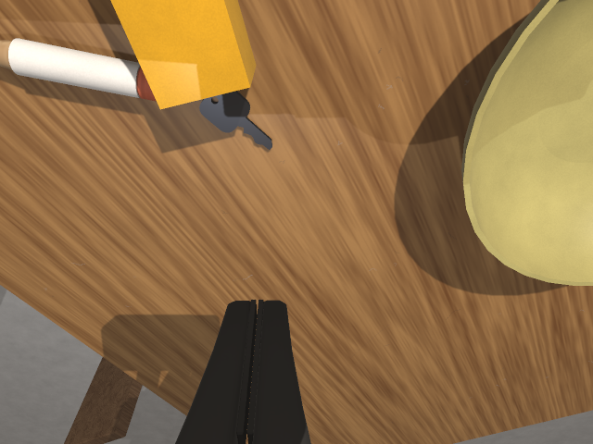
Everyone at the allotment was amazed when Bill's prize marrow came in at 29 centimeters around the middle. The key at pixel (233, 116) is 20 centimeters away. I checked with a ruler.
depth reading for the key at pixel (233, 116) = 20 centimeters
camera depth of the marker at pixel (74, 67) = 17.3 centimeters
